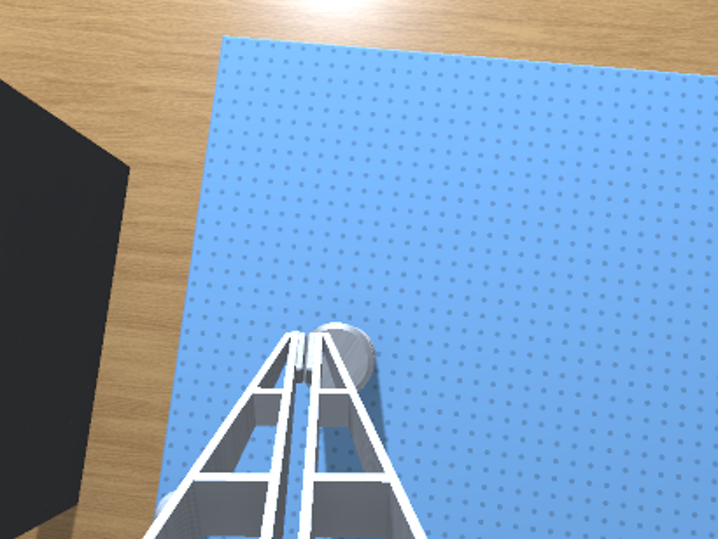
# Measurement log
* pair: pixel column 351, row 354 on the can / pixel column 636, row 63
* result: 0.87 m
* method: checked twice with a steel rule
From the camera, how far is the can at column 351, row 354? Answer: The distance between the lens and the can at column 351, row 354 is 0.355 m.
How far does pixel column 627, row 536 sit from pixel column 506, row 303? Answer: A straight line from pixel column 506, row 303 to pixel column 627, row 536 would be 0.176 m long.
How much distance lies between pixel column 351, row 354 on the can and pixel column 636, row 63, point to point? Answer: Taking depth into account, pixel column 351, row 354 on the can and pixel column 636, row 63 are 0.87 m apart.
